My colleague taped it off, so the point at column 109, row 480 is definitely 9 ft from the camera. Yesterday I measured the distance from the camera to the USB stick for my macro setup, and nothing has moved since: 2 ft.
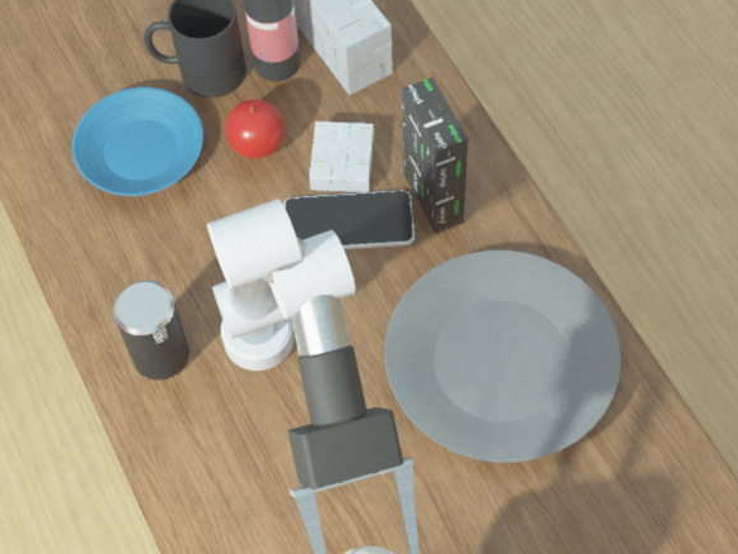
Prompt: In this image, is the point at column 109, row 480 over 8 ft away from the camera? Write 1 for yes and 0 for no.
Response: 1

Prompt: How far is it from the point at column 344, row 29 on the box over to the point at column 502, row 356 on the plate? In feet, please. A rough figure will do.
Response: 2

